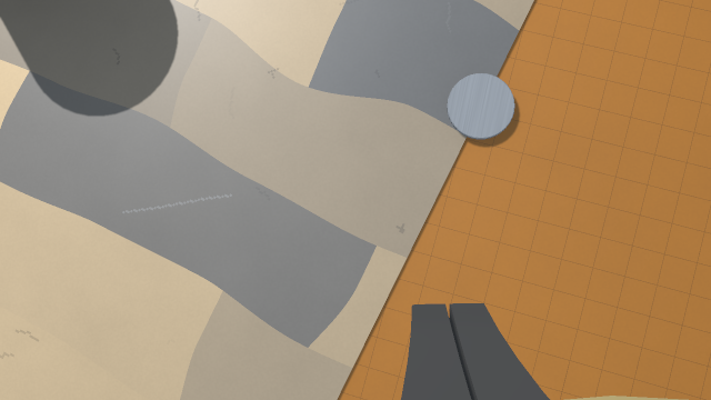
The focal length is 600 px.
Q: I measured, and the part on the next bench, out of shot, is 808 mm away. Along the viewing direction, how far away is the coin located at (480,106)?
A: Estimated at 177 mm.
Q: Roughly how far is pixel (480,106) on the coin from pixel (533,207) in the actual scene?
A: Somewhere around 34 mm.
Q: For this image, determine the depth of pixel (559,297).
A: About 173 mm.
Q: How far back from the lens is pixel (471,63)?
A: 180 mm.
